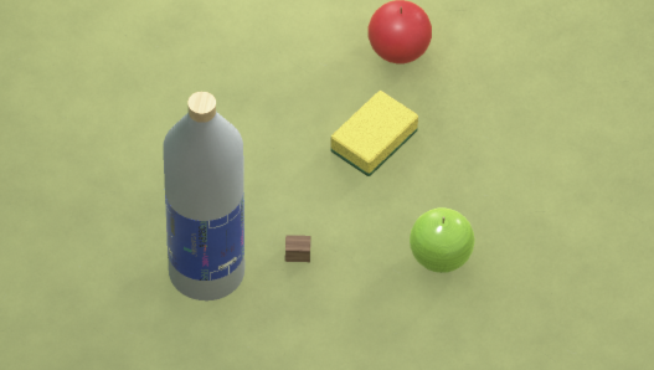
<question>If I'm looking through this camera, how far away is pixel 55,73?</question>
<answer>That's 394 cm.</answer>
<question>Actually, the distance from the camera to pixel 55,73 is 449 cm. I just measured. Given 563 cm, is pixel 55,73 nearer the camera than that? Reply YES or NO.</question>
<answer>YES</answer>
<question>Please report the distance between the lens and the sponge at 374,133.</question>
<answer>The camera is 439 cm from the sponge at 374,133.</answer>
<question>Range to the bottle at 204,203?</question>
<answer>It's 409 cm away.</answer>
